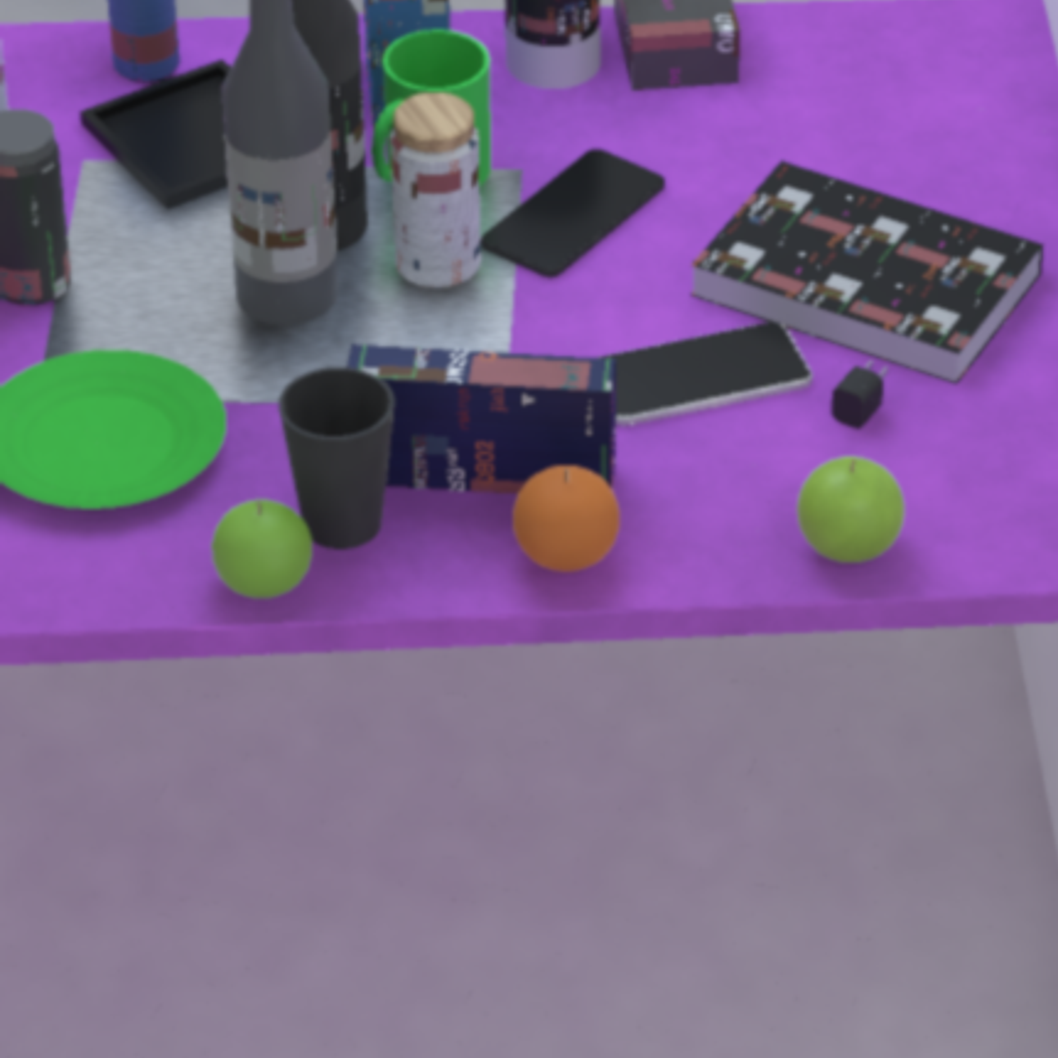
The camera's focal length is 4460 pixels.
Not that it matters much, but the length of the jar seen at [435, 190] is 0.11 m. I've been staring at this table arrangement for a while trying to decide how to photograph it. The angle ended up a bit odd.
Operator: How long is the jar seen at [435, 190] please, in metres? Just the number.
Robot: 0.11
